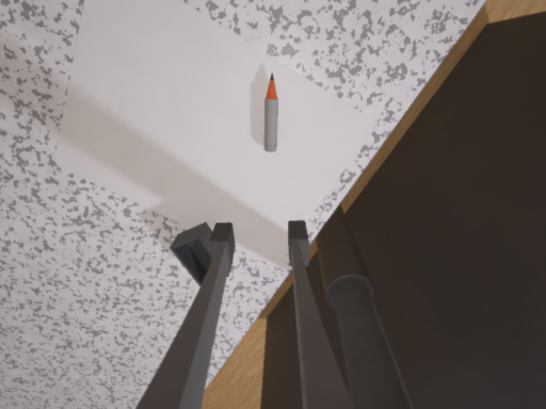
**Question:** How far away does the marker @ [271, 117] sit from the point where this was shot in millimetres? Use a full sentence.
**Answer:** The range from the camera to the marker @ [271, 117] is 369 mm.

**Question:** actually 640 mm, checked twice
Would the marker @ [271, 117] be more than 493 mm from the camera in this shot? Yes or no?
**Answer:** yes

